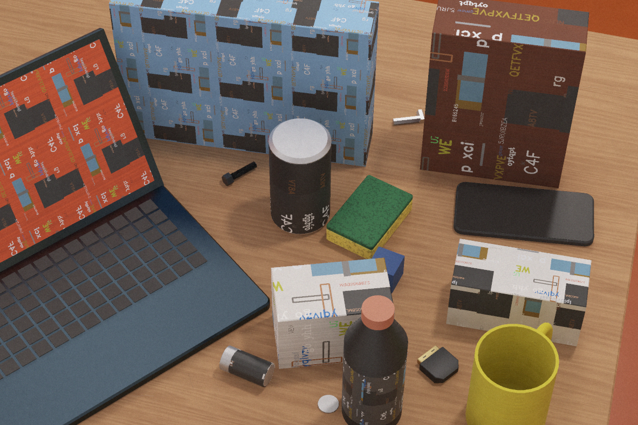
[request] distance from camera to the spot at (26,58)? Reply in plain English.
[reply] Looks like 5.7 feet.
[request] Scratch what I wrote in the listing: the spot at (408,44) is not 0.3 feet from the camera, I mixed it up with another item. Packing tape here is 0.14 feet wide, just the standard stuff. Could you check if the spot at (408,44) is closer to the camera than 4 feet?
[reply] no
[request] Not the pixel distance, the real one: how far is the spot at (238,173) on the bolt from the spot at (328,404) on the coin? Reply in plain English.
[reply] I'd say 1.1 feet.
